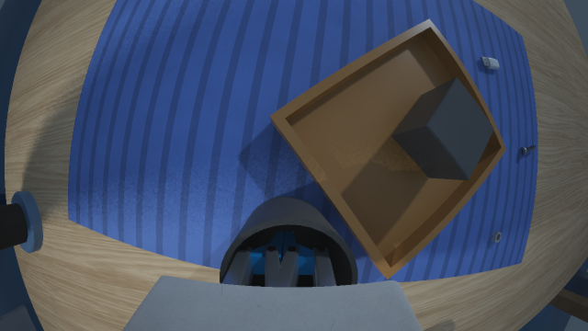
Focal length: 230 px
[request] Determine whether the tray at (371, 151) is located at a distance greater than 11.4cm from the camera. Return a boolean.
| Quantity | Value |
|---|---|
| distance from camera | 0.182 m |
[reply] True
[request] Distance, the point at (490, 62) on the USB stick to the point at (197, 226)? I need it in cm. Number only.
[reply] 36.8
